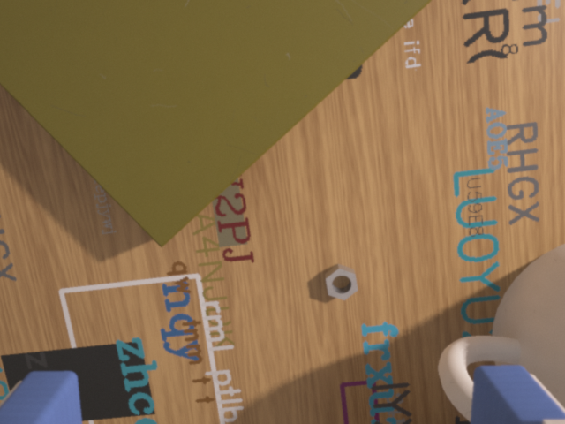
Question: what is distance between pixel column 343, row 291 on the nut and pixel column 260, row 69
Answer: About 102 mm, straight-line.

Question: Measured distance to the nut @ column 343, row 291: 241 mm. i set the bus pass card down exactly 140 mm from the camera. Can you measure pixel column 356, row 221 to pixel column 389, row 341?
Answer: I get 58 mm.

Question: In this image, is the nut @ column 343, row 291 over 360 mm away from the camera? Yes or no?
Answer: no

